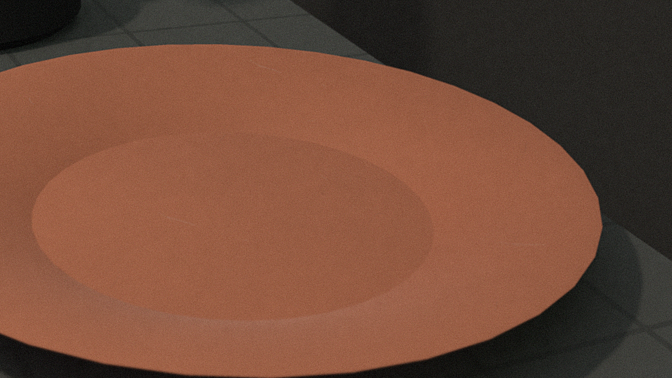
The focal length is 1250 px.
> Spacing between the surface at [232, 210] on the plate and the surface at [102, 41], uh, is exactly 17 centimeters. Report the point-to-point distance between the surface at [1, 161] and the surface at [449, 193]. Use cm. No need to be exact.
Approx. 14 centimeters
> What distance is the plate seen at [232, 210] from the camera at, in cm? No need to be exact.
Approx. 38 centimeters
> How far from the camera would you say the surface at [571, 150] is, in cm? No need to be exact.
Approx. 61 centimeters
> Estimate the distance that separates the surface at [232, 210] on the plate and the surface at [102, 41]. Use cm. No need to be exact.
17 centimeters
